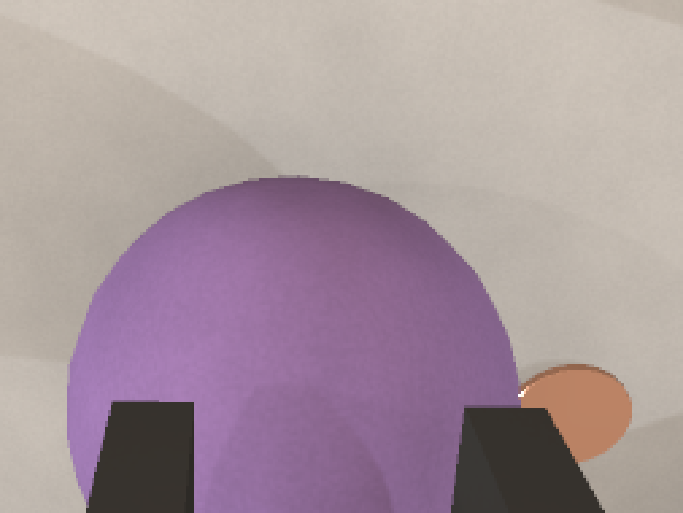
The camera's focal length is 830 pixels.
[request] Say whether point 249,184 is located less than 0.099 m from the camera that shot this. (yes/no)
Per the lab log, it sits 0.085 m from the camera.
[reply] Yes
